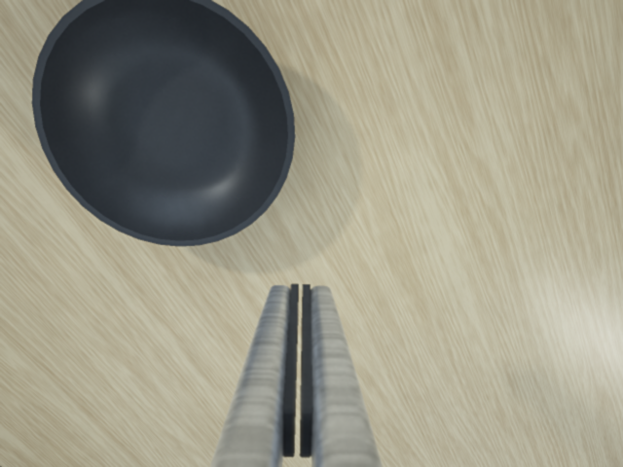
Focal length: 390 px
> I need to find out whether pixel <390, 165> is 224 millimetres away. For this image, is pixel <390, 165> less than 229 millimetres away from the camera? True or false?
true
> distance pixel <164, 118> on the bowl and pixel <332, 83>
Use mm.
80
